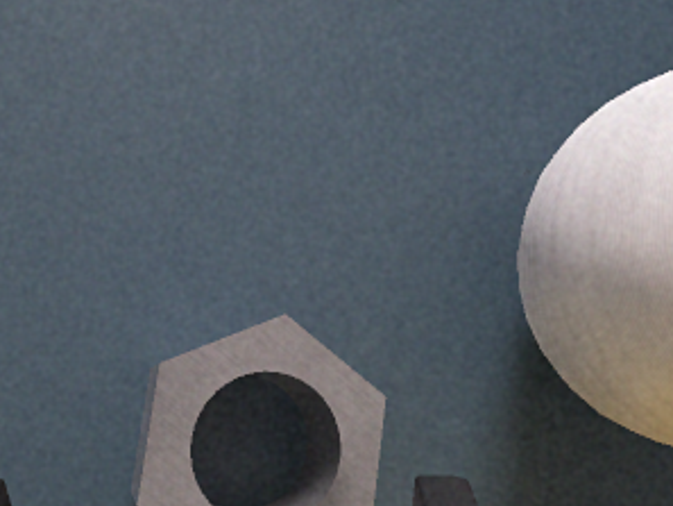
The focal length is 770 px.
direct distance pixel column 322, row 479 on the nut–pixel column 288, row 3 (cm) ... 9.5
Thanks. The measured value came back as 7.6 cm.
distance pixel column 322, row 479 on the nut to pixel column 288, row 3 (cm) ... 7.6
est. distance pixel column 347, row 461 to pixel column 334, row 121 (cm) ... 5.6
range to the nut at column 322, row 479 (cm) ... 10.4
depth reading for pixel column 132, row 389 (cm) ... 10.9
